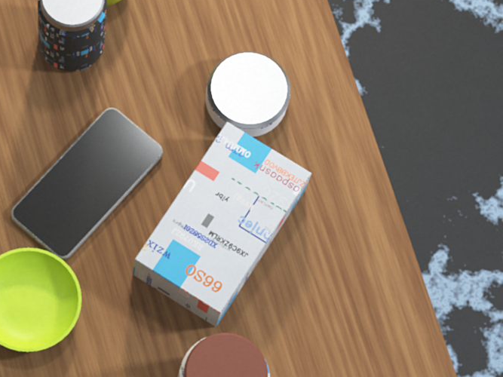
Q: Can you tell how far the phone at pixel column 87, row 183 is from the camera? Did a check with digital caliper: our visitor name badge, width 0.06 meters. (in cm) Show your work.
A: Physical size ≈ 7.7 cm
Edge pixels: (59, 158), (114, 208)
Size in the image = sqrt((114 - 59)^2 + (208 - 158)^2) = 74 px
Focal length ≈ 1950 px
Distance from the camera = focal length * physical size / size in the image = 1950 * 7.7 / 74 = 202.9 cm
